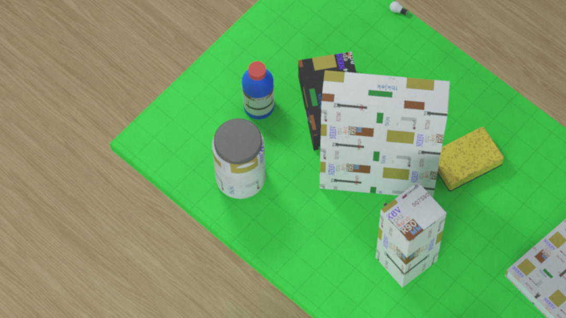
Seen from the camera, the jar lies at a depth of 2.69 m.
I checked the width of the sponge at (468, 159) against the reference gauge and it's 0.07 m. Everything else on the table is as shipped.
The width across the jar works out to 0.08 m.
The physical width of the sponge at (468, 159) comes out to 0.07 m.
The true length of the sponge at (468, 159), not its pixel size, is 0.11 m.
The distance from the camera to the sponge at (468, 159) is 2.67 m.
